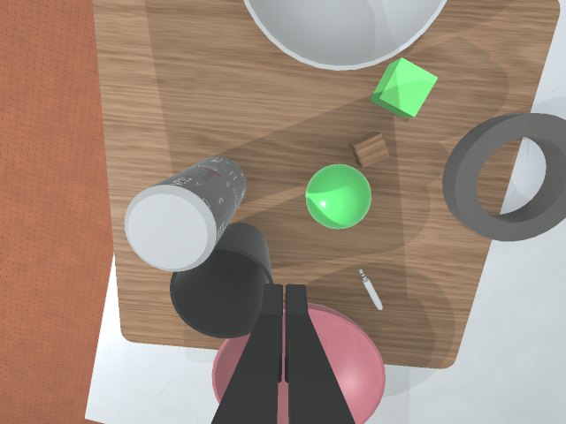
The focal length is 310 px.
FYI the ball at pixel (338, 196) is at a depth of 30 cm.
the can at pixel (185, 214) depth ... 21 cm
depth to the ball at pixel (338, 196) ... 30 cm
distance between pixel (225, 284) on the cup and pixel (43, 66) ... 144 cm
